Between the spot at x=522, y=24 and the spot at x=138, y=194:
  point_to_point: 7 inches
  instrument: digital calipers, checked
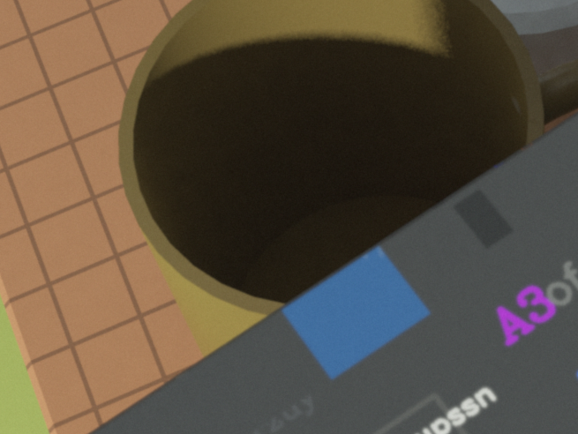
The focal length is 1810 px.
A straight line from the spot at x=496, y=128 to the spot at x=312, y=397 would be 9 inches long.
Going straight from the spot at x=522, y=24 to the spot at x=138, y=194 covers 7 inches.
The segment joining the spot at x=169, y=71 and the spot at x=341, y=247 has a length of 5 inches.
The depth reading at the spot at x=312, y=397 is 11 inches.
